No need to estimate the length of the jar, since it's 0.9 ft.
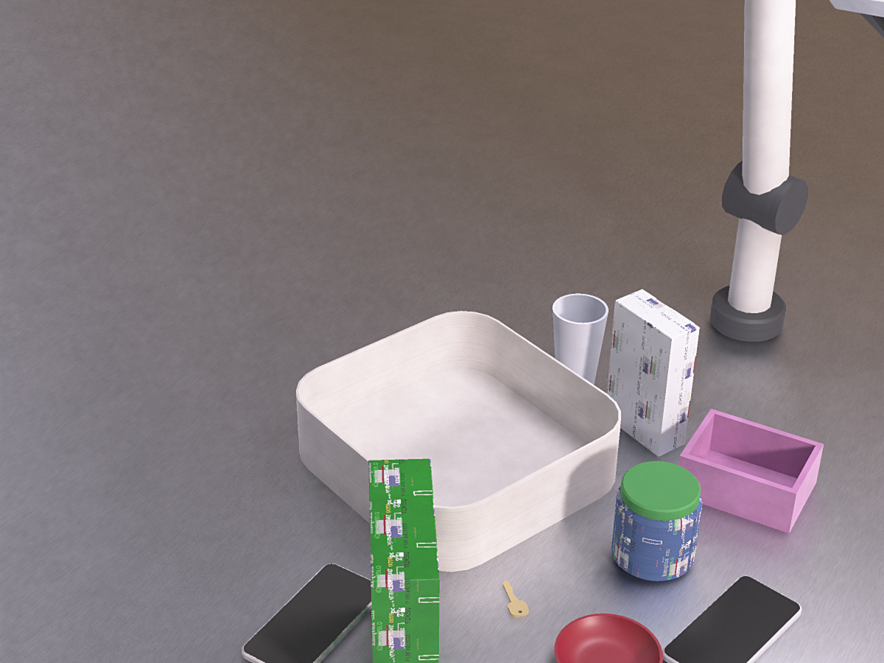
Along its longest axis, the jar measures 0.9 ft.
